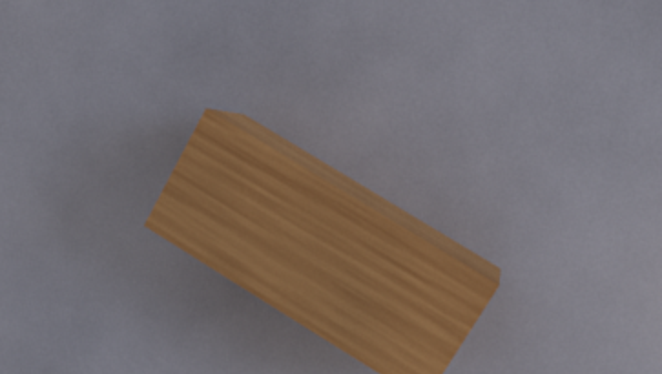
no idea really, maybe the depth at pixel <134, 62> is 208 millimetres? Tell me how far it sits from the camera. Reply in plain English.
Relative to the camera, pixel <134, 62> sits at a depth of 259 millimetres.
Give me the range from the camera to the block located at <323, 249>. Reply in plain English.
The camera depth at the block located at <323, 249> is 217 millimetres.
